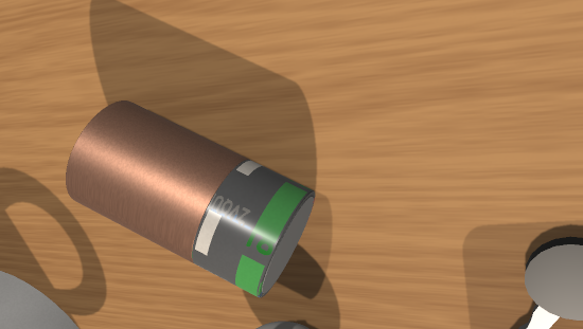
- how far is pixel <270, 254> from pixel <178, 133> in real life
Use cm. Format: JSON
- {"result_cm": 4.3}
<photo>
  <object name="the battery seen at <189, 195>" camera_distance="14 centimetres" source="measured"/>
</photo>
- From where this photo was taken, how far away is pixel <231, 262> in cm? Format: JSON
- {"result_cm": 13.9}
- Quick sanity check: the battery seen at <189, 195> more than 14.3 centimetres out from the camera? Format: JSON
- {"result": false}
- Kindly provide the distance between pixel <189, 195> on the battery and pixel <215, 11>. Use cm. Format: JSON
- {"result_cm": 4.7}
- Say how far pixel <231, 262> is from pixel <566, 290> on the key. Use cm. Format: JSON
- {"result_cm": 8.4}
